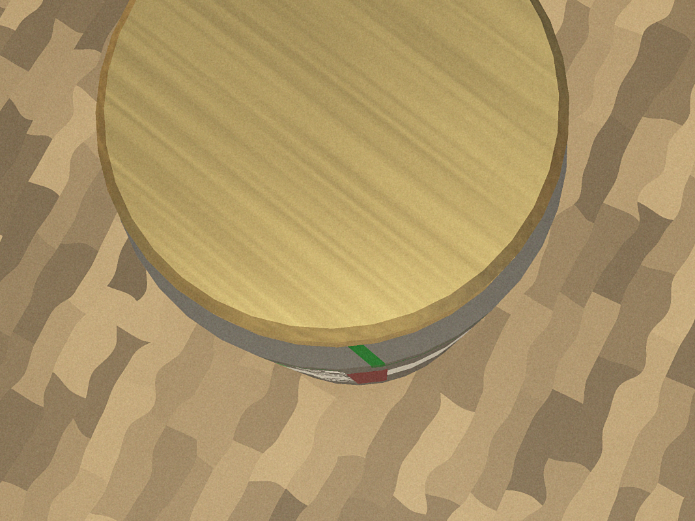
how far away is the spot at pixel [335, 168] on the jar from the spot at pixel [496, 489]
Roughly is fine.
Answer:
Around 17 cm.
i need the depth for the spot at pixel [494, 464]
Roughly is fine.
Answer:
28 cm.
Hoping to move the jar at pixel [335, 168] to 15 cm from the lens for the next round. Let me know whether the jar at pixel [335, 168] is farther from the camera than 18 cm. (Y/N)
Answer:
N
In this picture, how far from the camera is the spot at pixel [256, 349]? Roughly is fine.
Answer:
16 cm or so.
